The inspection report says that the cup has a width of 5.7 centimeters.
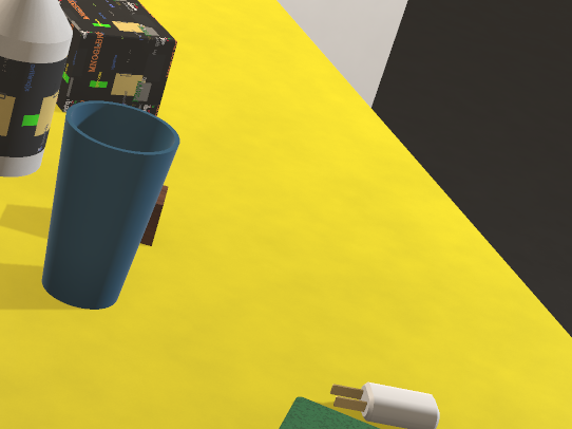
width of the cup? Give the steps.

Physical span ≈ 5.7 cm (from the question)
Answer: 5.7 cm
